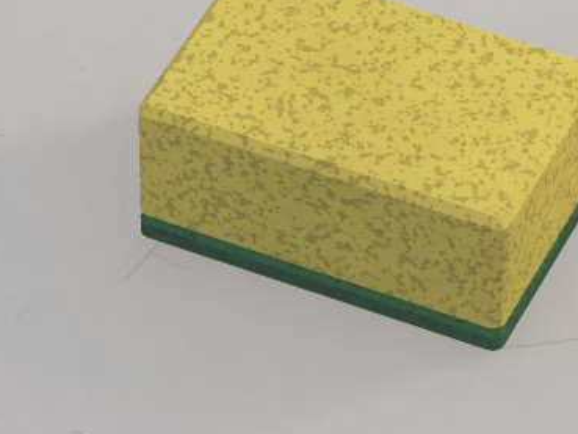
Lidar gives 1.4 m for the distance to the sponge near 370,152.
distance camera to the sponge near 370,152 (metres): 1.4
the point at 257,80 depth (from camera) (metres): 1.42
